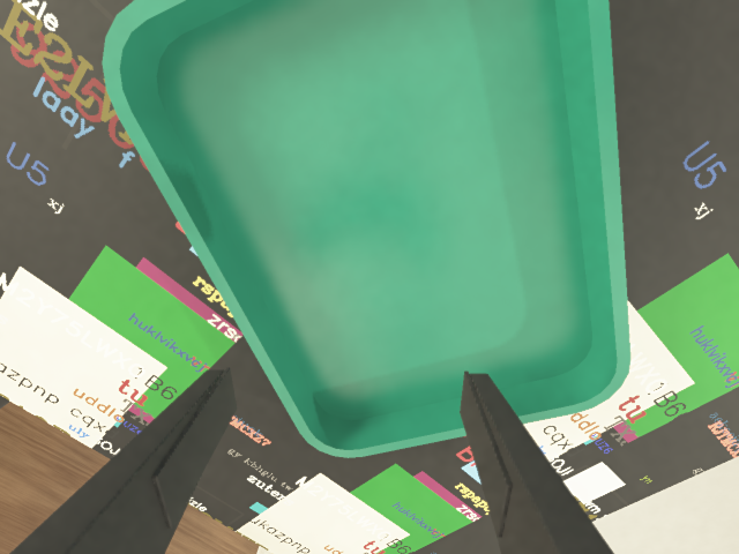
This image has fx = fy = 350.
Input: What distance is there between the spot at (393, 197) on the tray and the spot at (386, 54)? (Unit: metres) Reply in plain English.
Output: ~0.051m
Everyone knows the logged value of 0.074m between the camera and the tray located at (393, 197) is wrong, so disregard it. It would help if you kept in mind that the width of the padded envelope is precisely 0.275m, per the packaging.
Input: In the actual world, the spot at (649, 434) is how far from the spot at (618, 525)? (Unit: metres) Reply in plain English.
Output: Approximately 2.072m.
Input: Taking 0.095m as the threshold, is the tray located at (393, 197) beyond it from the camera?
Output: yep
